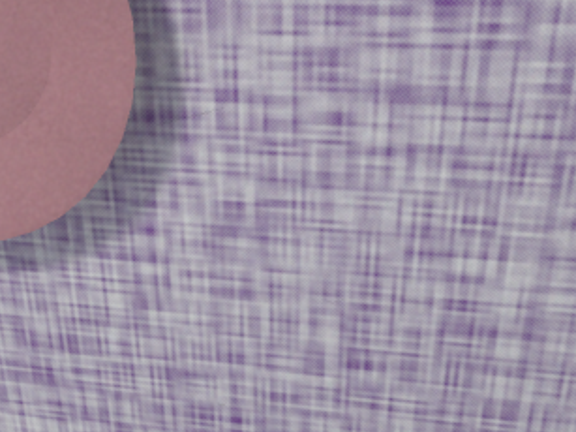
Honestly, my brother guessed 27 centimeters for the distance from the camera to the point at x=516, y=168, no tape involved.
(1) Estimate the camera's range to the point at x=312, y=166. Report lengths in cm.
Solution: Its depth is about 36.2 centimeters.
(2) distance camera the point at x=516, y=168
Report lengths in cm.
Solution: Its depth is about 35 centimeters.
